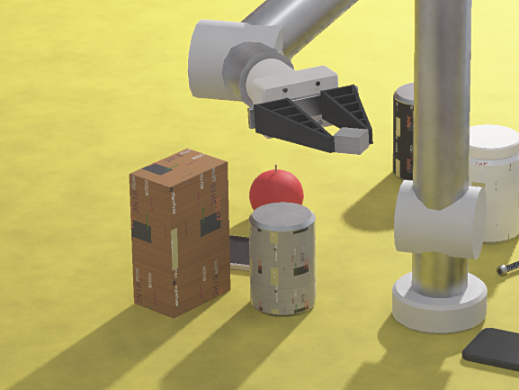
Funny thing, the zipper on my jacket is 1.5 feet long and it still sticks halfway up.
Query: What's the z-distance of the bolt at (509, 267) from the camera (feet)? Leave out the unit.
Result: 10
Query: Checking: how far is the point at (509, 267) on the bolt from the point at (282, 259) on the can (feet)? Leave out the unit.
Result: 0.9
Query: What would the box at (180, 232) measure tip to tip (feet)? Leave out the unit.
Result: 0.6
